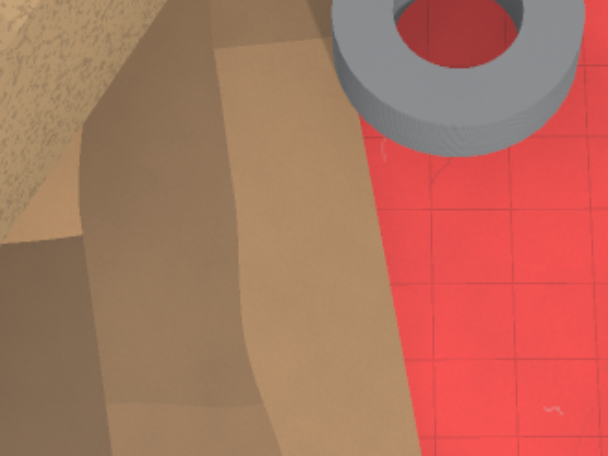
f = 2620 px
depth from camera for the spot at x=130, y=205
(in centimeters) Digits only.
64.2

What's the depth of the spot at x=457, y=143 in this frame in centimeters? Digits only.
63.8

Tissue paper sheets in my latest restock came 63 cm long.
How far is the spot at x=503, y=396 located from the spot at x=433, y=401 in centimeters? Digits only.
1.7

